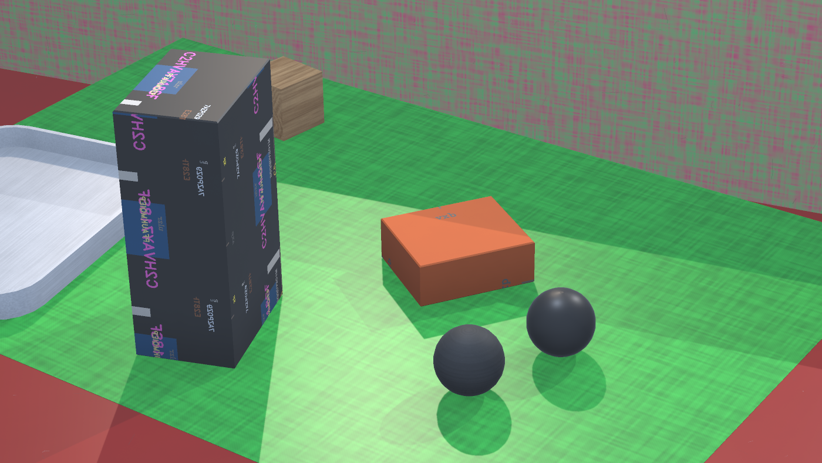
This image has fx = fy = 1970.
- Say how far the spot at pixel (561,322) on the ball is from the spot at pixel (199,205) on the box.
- 228 mm
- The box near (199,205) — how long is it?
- 193 mm
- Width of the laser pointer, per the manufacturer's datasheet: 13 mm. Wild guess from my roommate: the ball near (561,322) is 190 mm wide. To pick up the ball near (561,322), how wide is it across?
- 42 mm
